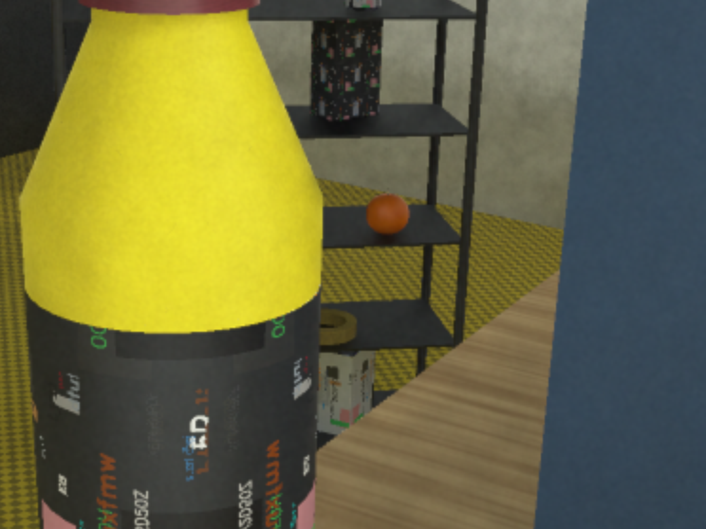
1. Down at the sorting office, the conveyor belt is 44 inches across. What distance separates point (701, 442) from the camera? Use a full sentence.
Relative to the camera, point (701, 442) sits at a depth of 8.1 inches.
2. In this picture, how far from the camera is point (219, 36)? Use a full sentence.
The distance between the lens and point (219, 36) is 8.2 inches.
